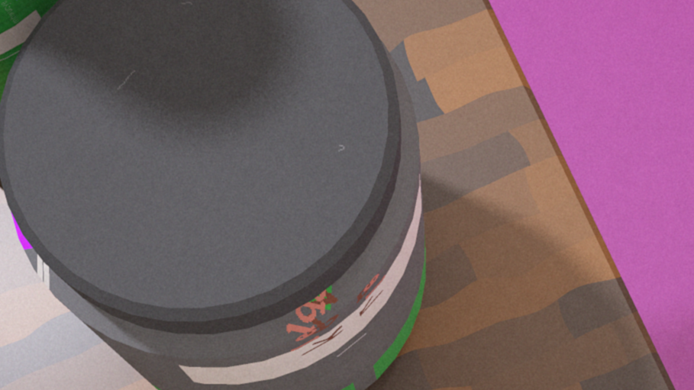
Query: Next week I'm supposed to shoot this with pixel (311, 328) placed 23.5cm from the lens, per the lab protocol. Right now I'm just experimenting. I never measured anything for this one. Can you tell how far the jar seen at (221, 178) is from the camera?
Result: 26.8cm.
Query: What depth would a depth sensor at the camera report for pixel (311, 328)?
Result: 27.9cm.
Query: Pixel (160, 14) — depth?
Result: 27.9cm.
